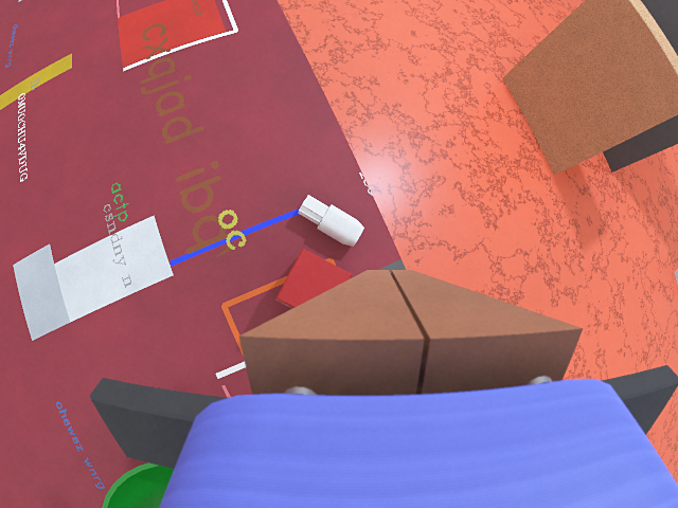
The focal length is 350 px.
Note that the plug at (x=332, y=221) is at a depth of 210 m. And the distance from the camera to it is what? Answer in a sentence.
About 210 millimeters, going by the photo. Is 210 m a typo?
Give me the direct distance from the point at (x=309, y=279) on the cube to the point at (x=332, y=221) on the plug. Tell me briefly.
Close to 43 millimeters.
